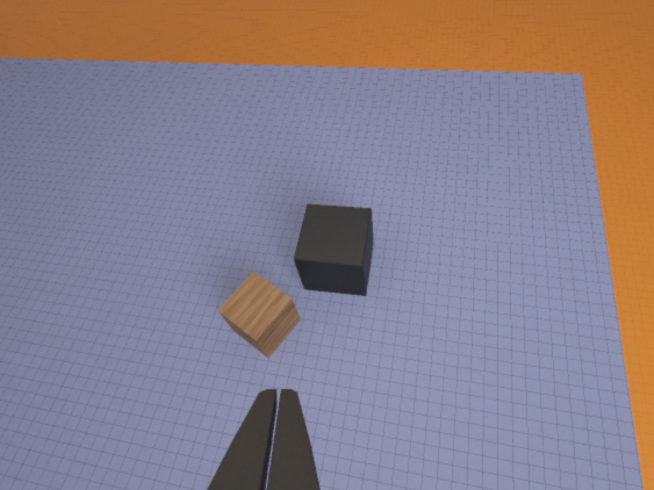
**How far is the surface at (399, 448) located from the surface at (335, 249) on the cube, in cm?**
Straight-line distance, the surface at (335, 249) on the cube to the surface at (399, 448): 14.5 cm.

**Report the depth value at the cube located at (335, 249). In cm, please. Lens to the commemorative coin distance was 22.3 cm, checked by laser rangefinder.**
The distance from the camera to the cube located at (335, 249) is 33.5 cm.

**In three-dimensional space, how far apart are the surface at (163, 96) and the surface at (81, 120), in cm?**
Straight-line distance, the surface at (163, 96) to the surface at (81, 120): 10 cm.

